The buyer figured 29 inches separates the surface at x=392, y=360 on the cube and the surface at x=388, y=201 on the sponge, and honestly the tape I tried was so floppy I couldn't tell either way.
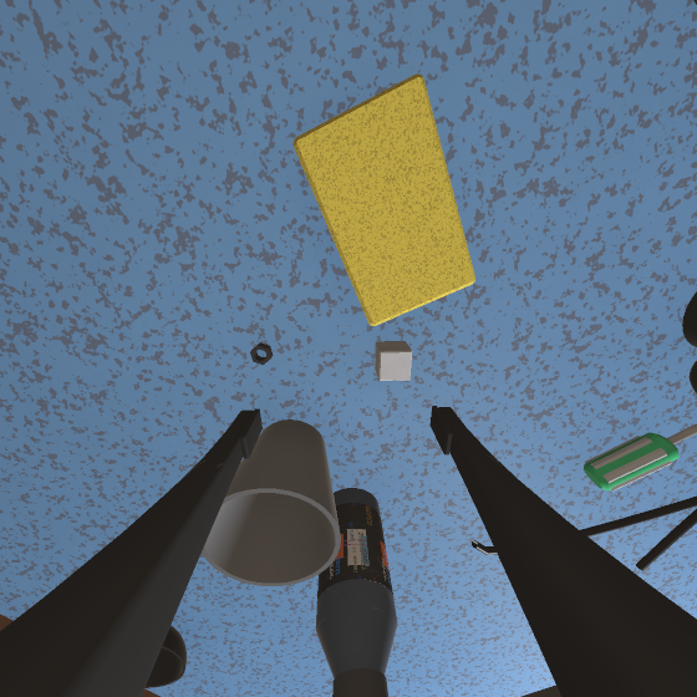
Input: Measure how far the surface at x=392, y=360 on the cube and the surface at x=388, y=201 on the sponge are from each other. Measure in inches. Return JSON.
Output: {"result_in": 3.6}
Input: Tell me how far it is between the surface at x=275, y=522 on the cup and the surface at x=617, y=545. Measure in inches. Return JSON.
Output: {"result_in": 14}
